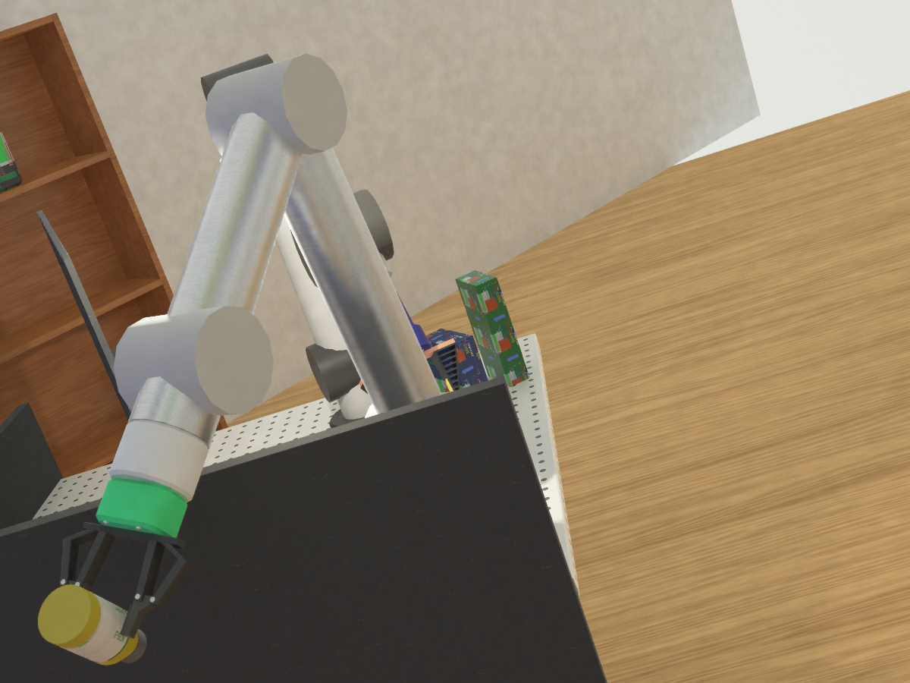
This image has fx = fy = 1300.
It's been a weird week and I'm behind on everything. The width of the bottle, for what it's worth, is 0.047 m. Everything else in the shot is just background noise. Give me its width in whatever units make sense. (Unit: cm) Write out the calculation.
Real size ≈ 4.7 cm (your figure)
So the width is 4.7 cm.
